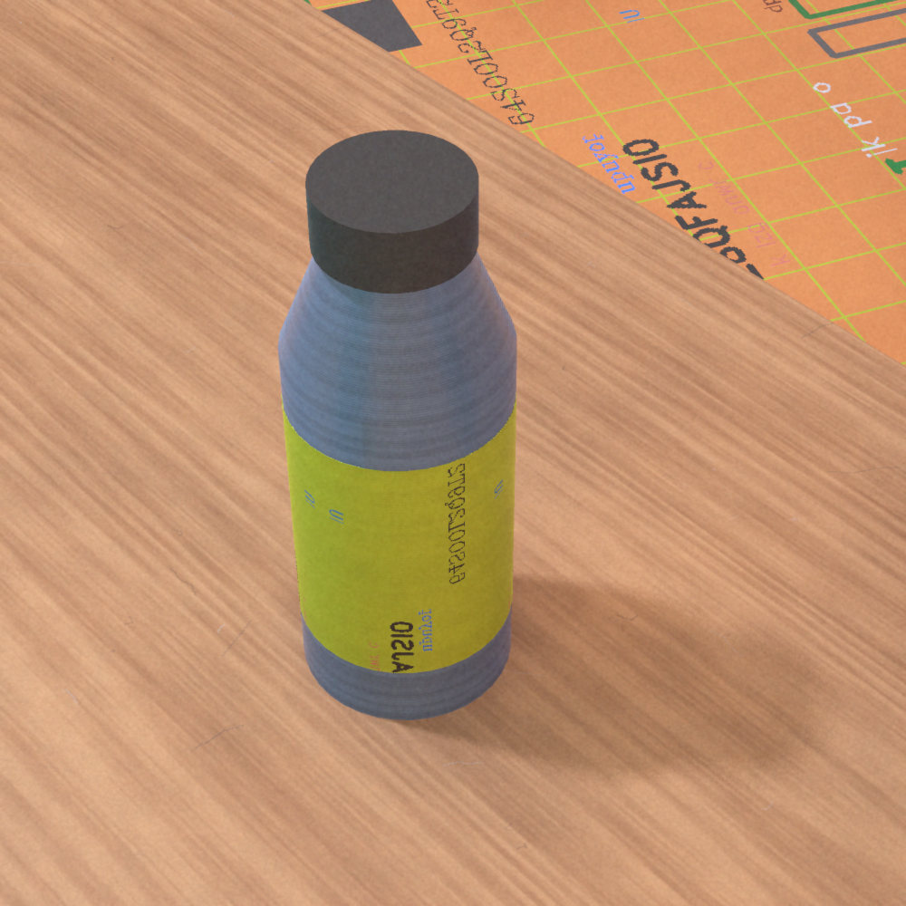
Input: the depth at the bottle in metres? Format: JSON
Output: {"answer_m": 0.36}
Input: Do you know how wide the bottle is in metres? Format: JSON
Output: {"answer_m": 0.043}
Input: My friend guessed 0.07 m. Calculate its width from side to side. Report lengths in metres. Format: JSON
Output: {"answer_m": 0.043}
